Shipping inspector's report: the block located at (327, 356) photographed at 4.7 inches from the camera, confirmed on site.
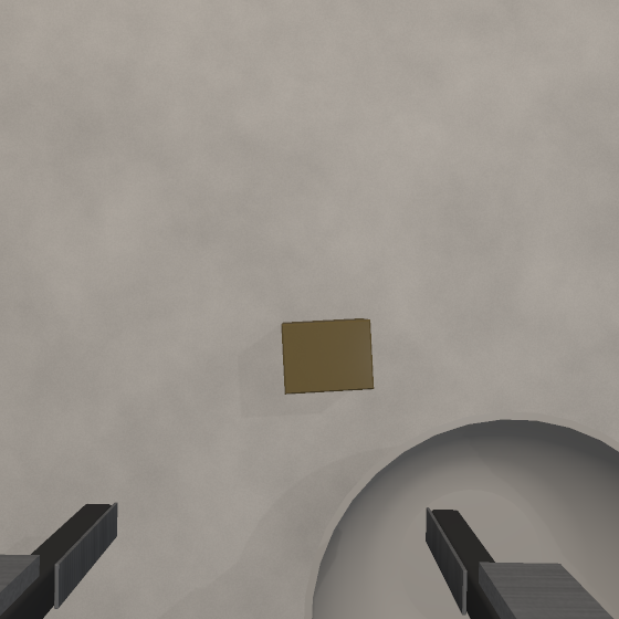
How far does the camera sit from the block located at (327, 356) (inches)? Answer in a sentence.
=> The camera is 4.7 inches from the block located at (327, 356).
